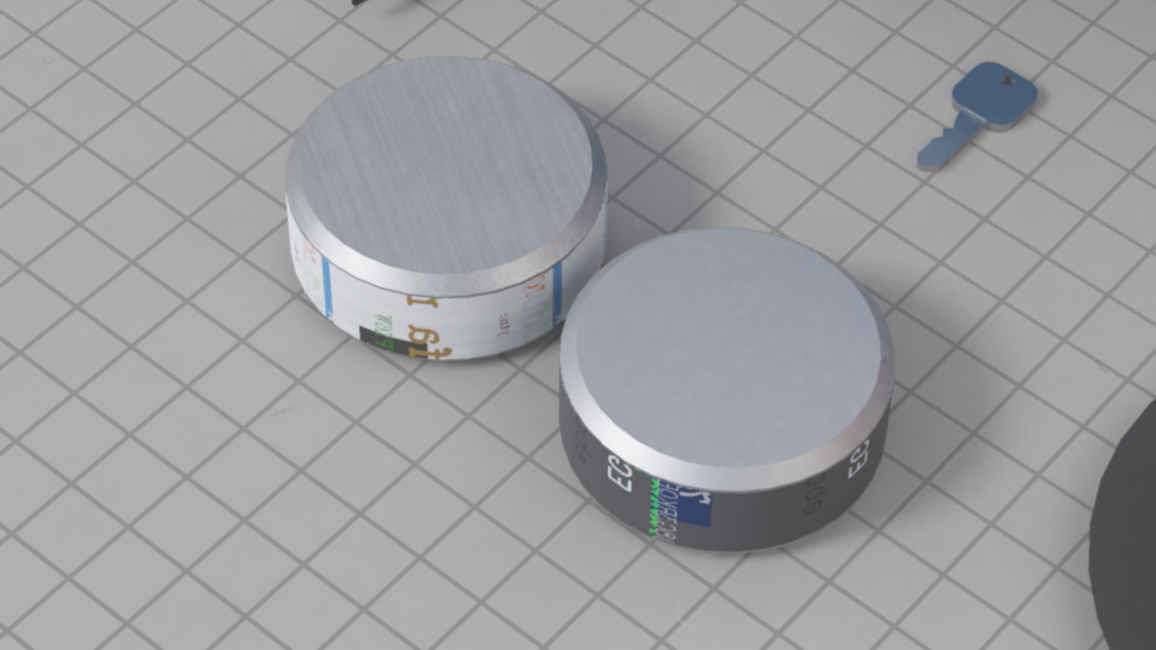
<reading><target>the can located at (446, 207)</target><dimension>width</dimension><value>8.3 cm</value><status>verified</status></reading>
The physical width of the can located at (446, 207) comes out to 8.3 cm.
